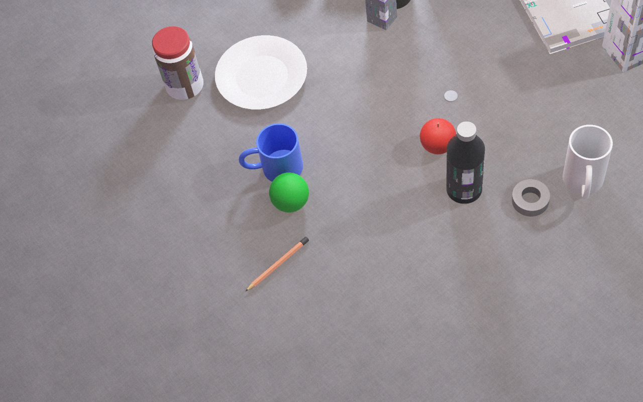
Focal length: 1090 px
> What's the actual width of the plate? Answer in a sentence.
I'd estimate 0.6 ft.
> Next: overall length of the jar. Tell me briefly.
0.5 ft end to end.
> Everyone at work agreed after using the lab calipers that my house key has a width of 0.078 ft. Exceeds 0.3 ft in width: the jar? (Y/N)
N
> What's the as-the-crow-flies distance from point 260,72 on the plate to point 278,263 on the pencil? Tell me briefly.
Somewhere around 1.3 ft.
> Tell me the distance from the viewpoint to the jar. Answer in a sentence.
The jar sits about 6.3 ft away.
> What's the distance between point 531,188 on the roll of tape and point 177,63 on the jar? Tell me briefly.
2.2 ft or so.
